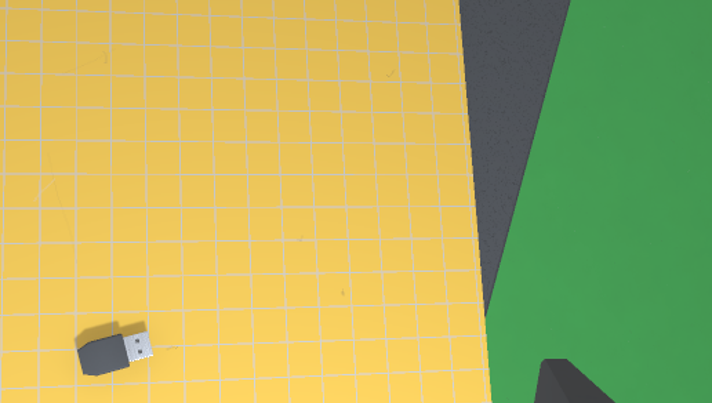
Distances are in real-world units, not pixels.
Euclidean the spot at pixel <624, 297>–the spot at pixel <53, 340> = 46 inches
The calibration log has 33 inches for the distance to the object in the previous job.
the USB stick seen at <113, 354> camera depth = 15 inches
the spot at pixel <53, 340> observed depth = 15 inches
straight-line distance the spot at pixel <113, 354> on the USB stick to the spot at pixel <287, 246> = 4 inches
